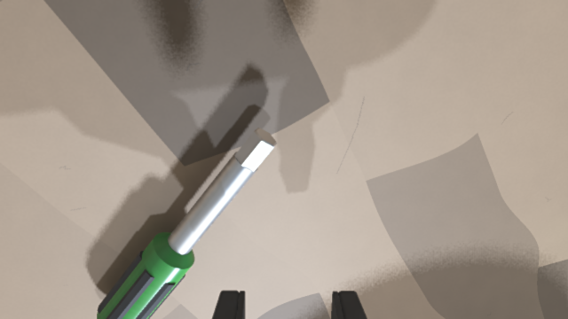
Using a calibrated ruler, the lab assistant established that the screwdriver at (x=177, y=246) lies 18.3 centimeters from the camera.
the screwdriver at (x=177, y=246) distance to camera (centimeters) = 18.3
